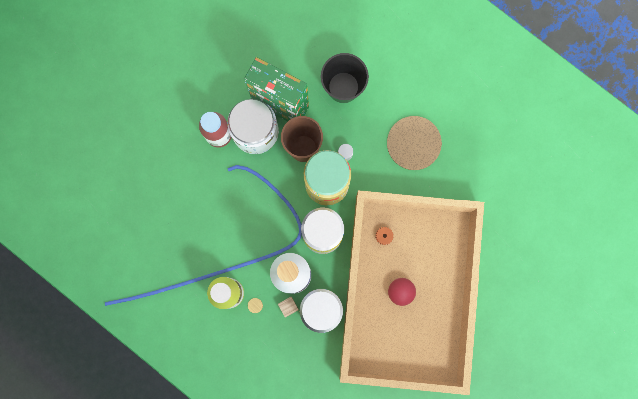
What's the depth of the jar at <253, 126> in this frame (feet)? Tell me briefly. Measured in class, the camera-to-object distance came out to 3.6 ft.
It's 3.6 ft away.
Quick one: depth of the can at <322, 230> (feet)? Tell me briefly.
That's 3.5 ft.
